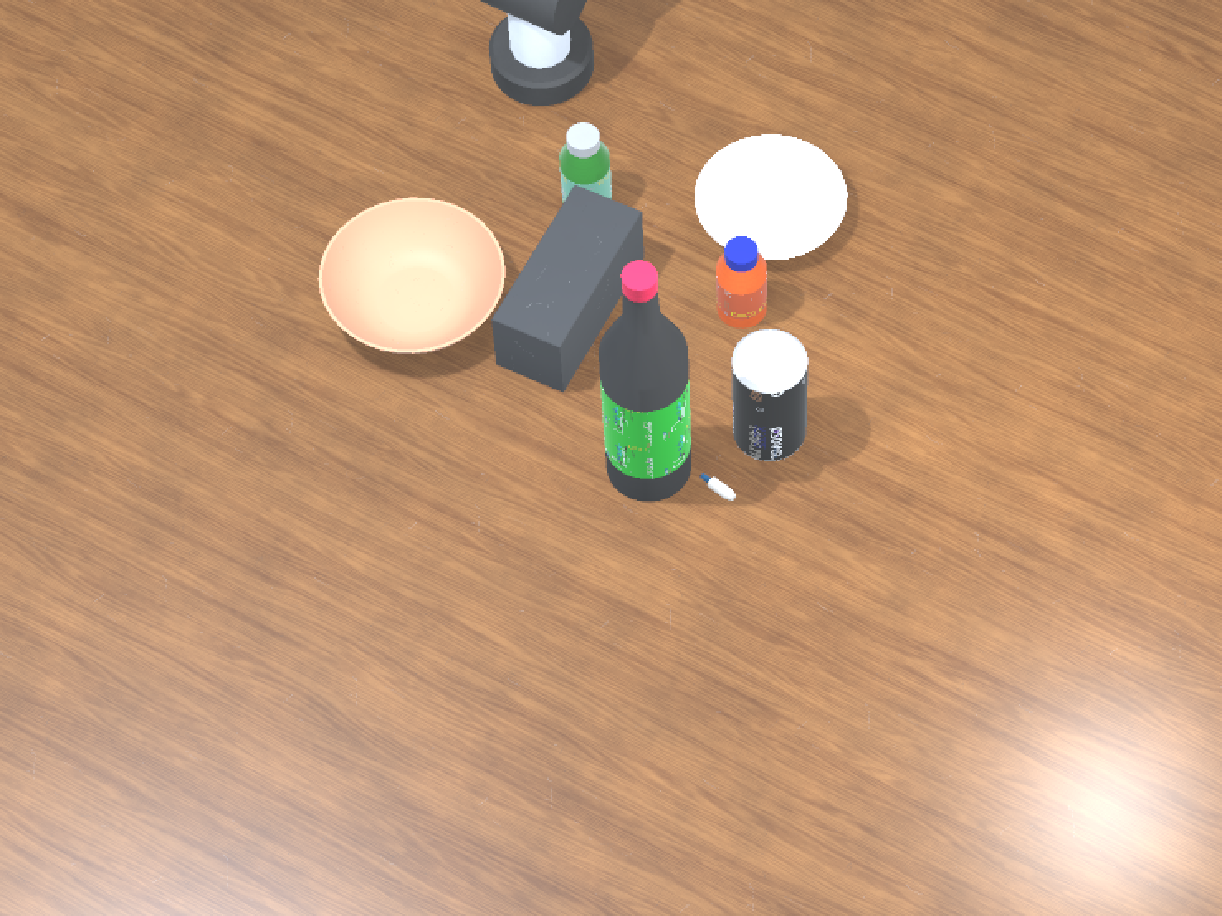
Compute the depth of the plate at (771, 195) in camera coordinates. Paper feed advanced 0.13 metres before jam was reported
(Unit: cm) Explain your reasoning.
Actual span ≈ 13.6 cm
Edge pixels: (701, 173), (840, 217)
Apparent span = √((840 - 701)² + (217 - 173)²) = 146 px
Focal length ≈ 3760 px
Depth = focal length · actual span / apparent span = 3760 · 13.6 / 146 = 350.2 cm
